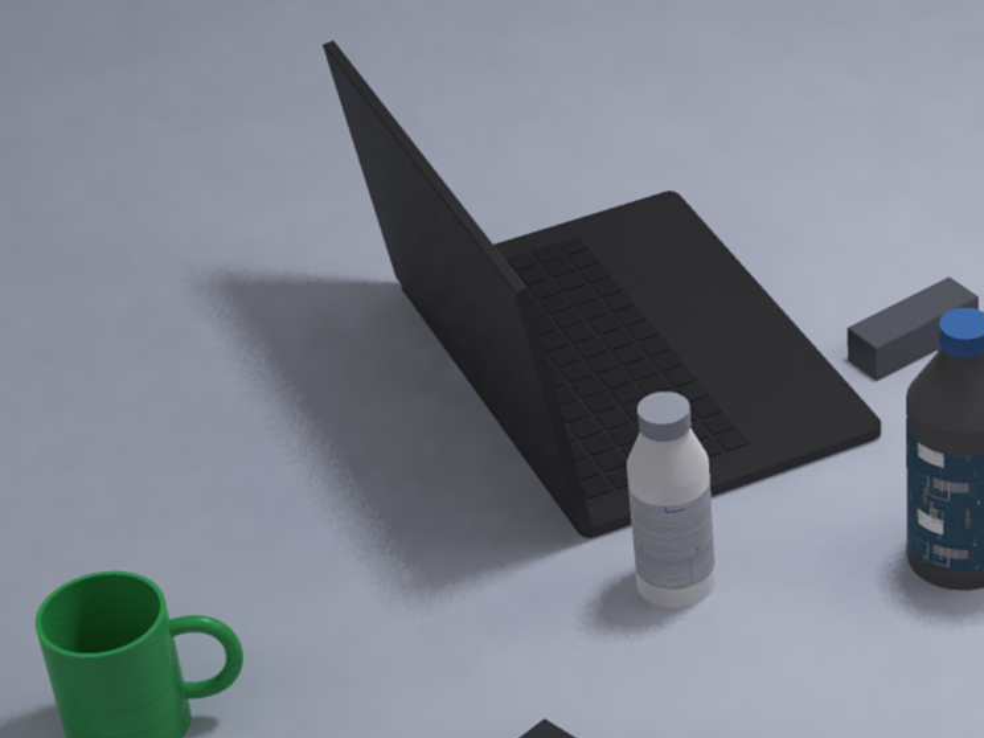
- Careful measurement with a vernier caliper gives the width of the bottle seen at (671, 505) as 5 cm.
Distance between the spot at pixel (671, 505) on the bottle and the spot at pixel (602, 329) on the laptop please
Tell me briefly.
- 30 cm
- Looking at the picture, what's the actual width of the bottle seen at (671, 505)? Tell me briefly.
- It's 5 cm, as stated.
